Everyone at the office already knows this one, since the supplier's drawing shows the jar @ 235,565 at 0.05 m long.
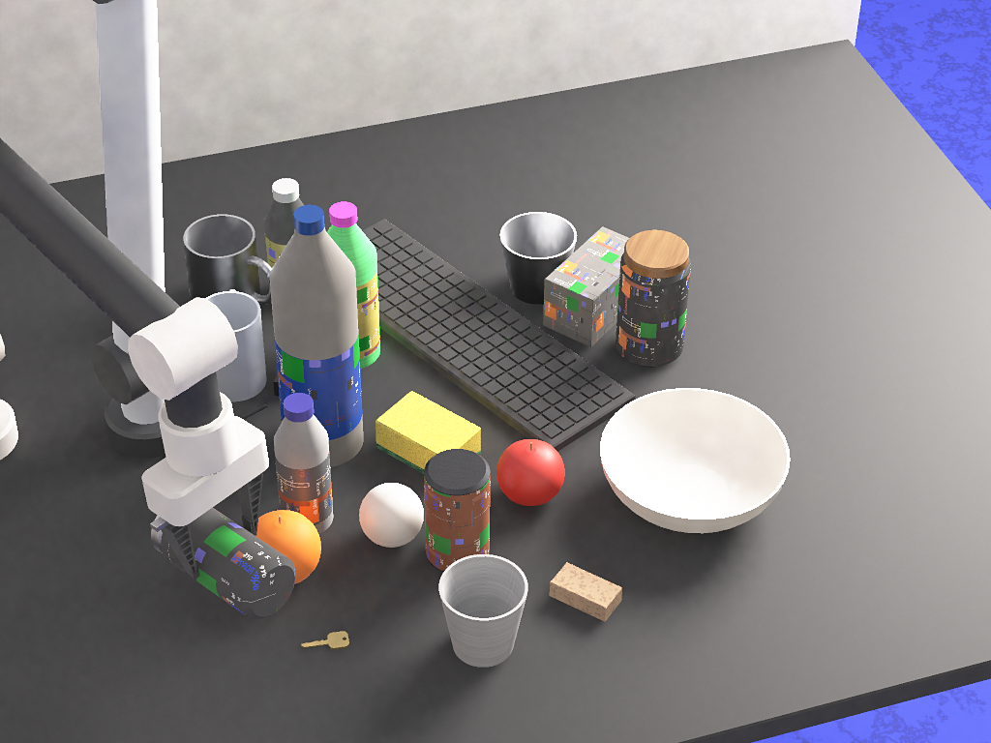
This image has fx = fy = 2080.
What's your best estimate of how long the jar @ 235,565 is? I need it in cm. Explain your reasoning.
True size ≈ 5.0 cm, as given
There's nothing to calculate: the length is 5.0 cm.
